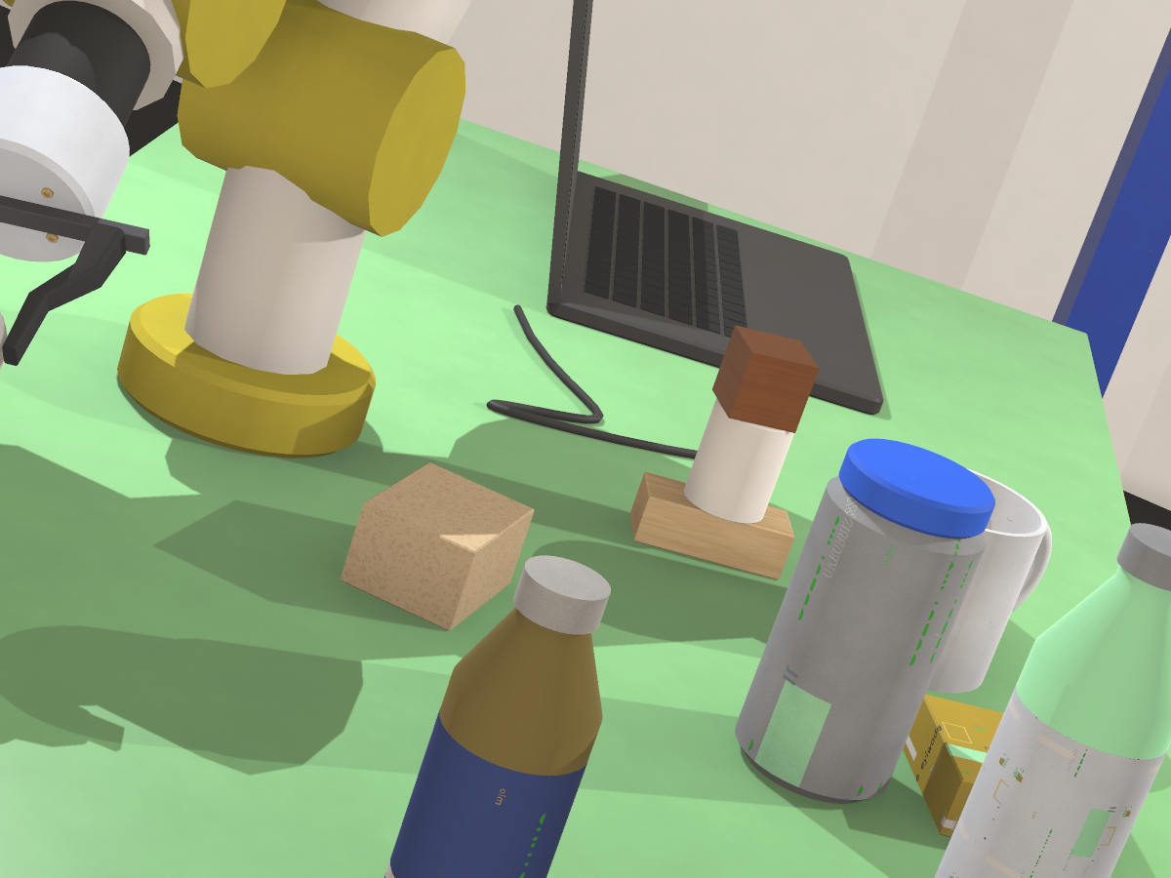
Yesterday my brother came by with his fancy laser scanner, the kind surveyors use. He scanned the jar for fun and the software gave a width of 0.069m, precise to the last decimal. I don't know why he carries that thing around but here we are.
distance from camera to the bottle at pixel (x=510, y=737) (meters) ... 0.791
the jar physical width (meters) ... 0.069
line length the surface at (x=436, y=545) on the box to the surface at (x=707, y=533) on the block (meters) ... 0.209
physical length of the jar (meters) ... 0.154
